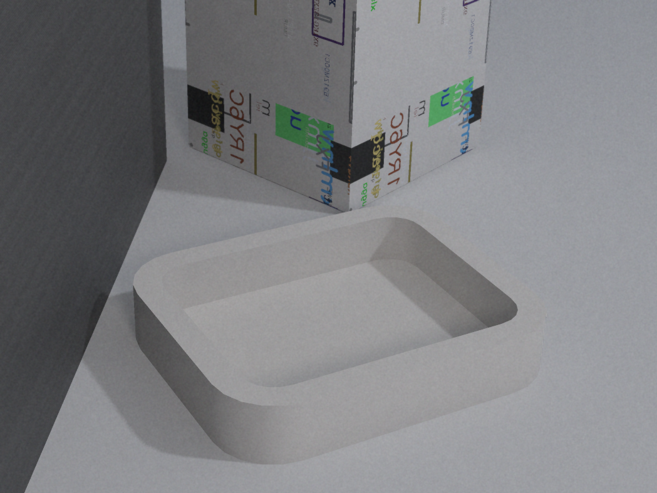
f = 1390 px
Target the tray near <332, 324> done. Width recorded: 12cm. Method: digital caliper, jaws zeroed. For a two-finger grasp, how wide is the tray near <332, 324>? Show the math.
Physical size = 12.0 cm (given)
No estimate is needed, so the answer is 12.0 cm.
